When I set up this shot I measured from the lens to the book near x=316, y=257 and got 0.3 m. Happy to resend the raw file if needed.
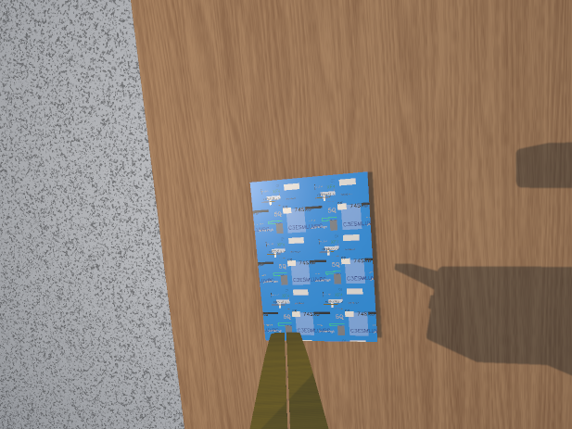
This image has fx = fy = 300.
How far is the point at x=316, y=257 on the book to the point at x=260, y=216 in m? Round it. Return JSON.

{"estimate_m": 0.07}

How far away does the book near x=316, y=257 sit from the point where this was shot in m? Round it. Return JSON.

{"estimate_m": 0.3}

